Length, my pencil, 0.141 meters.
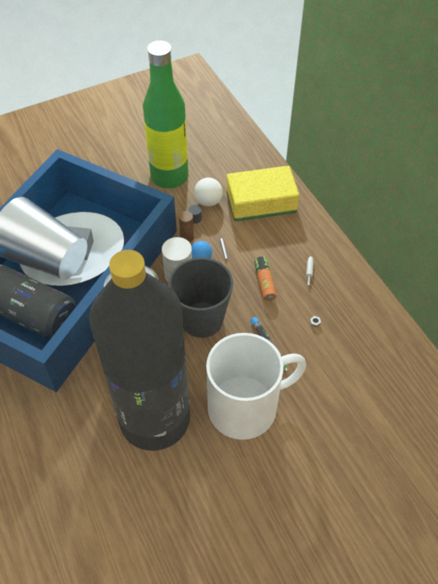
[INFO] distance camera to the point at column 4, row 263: 0.966 meters
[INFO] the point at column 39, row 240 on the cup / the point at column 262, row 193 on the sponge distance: 0.33 meters
